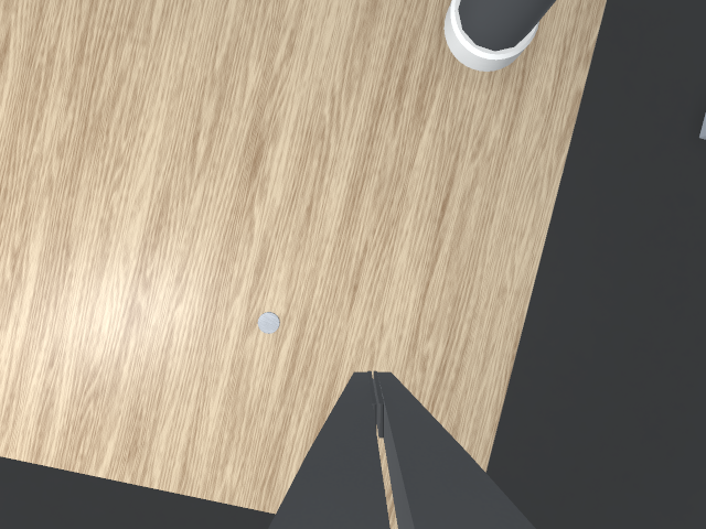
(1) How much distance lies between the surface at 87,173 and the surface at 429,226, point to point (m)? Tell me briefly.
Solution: Straight line: 0.36 metres.
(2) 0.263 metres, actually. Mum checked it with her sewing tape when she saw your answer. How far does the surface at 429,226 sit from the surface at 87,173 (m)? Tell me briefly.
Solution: Straight line: 0.263 metres.
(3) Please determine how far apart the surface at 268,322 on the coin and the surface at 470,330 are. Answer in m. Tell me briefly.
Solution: Straight line: 0.159 metres.
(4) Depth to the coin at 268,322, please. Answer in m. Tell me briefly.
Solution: It's 0.208 metres away.
